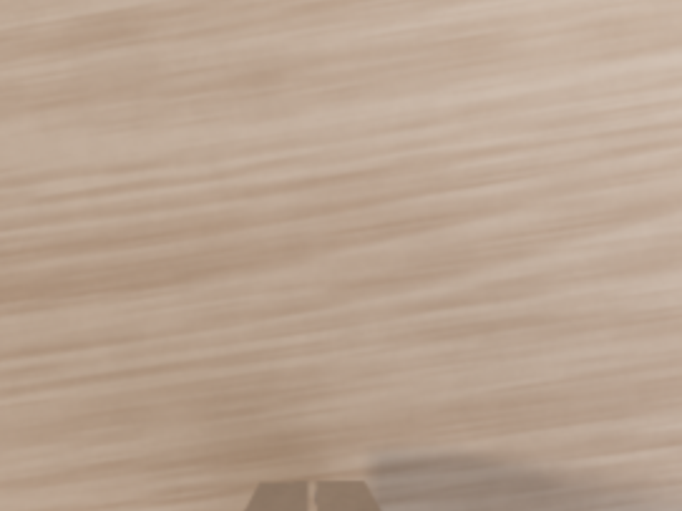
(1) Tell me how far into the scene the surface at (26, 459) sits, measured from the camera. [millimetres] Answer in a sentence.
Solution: That's 116 millimeters.
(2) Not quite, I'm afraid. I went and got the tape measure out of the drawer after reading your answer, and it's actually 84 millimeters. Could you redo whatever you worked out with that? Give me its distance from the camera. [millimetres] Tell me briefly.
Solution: 84 millimeters.
